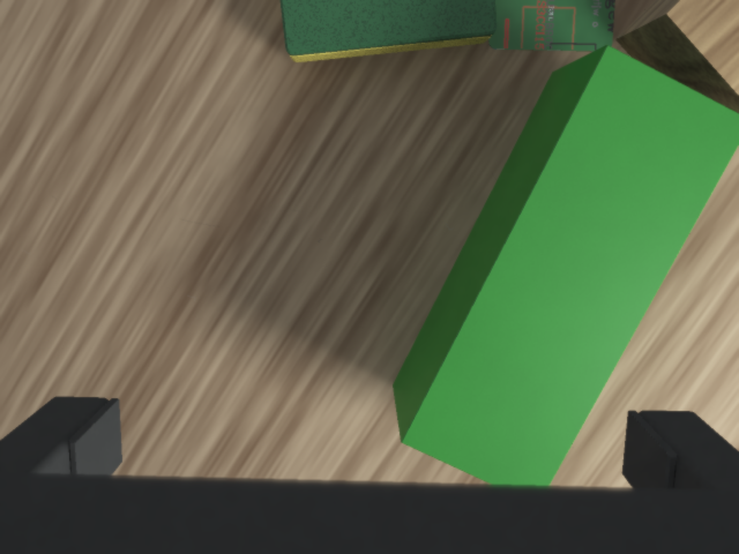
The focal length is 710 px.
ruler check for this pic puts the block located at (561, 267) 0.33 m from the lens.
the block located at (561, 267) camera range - 0.33 m
